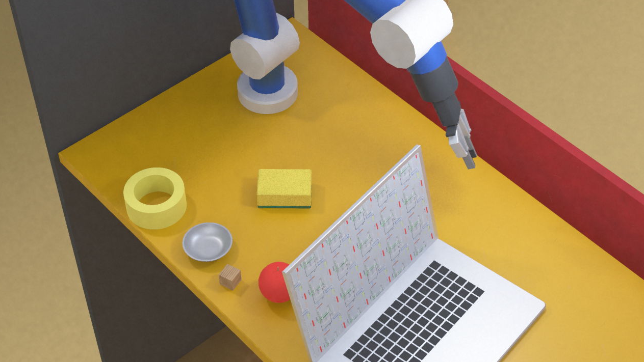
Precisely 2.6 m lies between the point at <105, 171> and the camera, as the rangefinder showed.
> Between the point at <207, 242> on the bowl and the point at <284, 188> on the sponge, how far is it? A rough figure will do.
about 0.2 m
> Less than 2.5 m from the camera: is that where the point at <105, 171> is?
no
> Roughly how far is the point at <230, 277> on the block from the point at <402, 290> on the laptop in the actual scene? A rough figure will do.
about 0.3 m
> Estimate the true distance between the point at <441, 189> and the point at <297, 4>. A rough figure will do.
about 2.1 m
